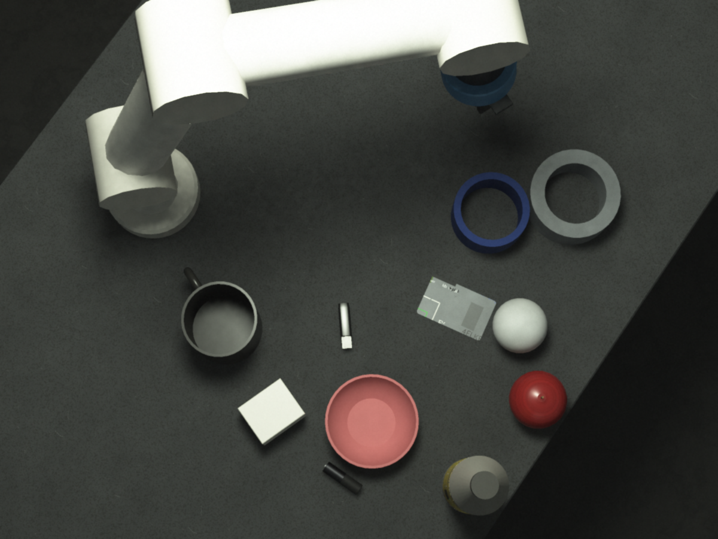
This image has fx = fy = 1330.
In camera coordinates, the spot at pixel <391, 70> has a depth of 5.6 feet.
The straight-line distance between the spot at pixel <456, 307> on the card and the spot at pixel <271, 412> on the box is 0.9 feet.
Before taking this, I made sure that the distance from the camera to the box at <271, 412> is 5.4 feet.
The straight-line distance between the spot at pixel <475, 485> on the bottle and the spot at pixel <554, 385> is 0.7 feet.
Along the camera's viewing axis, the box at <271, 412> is 5.4 feet out.
